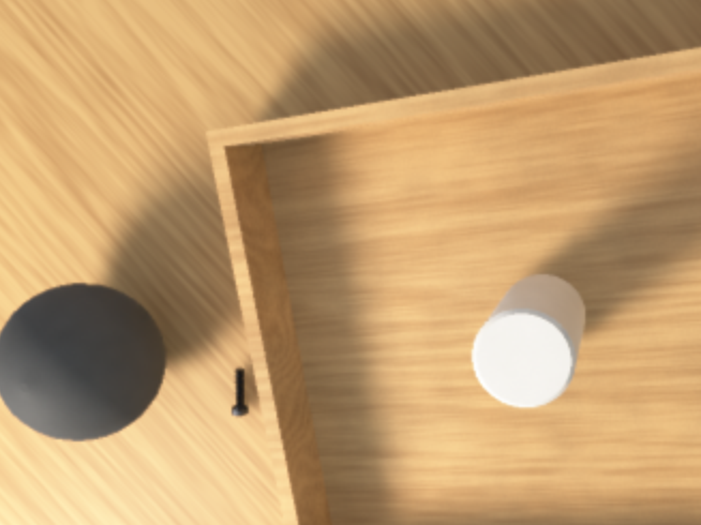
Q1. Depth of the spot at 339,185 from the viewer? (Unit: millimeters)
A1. Roughly 309 mm from the viewpoint.

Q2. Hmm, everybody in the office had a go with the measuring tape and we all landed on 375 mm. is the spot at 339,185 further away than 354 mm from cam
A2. yes

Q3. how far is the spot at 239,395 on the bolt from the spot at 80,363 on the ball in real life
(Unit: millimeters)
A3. Straight line: 86 mm.

